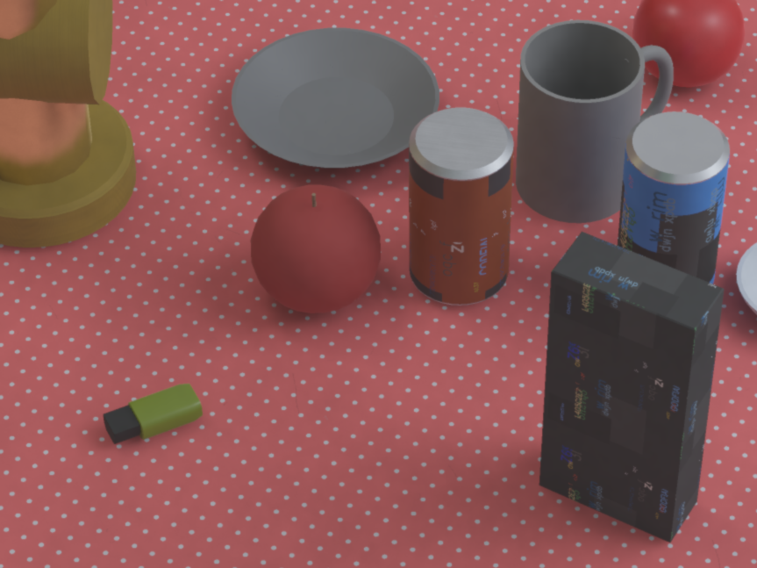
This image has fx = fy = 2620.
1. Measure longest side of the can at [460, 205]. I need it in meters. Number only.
0.13
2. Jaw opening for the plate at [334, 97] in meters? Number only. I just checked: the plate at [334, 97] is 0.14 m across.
0.14
